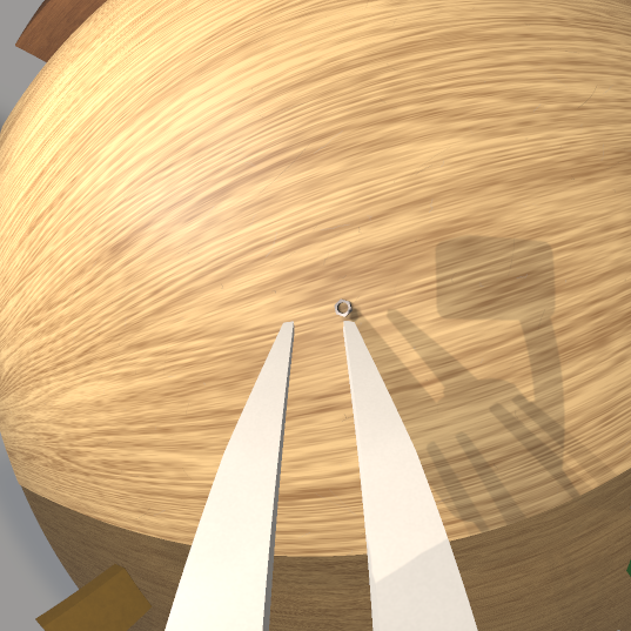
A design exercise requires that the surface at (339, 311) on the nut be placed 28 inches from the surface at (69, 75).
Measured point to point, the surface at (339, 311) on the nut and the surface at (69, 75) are 26.7 inches apart.
